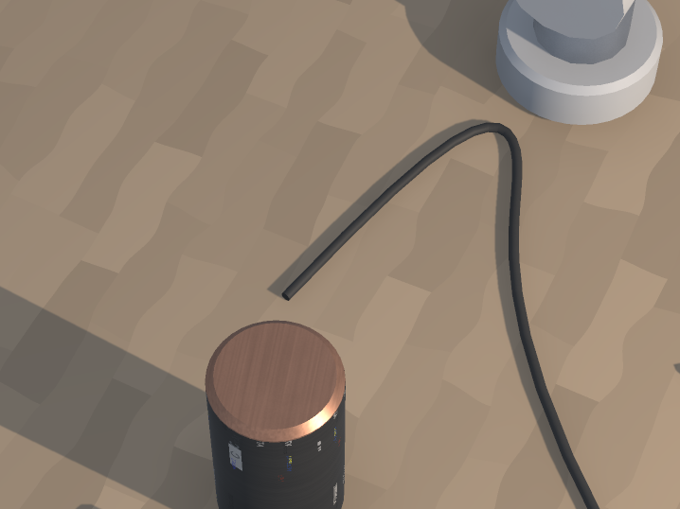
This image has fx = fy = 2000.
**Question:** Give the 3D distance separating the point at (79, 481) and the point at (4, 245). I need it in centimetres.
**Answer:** 15.8 centimeters

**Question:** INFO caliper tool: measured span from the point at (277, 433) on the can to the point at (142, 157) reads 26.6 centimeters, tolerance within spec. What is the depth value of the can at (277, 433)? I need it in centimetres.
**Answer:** 84.4 centimeters

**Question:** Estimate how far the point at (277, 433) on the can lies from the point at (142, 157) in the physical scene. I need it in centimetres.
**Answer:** 26.6 centimeters

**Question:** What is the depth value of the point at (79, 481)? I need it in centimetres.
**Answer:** 95.5 centimeters

